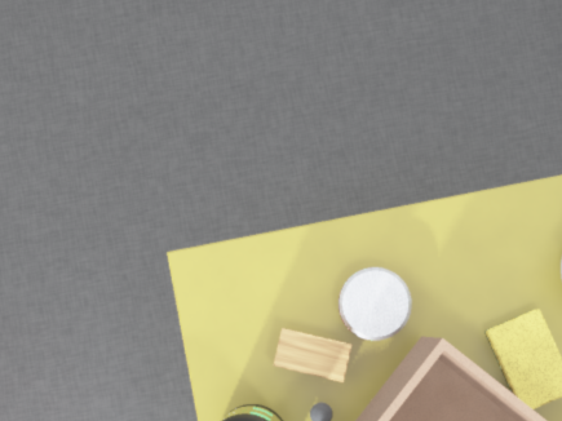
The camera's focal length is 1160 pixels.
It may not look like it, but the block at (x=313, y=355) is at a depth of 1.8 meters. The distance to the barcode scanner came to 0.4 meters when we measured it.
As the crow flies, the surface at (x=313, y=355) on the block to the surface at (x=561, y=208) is 0.5 meters.
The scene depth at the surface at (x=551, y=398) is 1.8 meters.
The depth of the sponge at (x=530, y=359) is 1.8 meters.
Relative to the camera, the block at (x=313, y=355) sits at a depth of 1.8 meters.
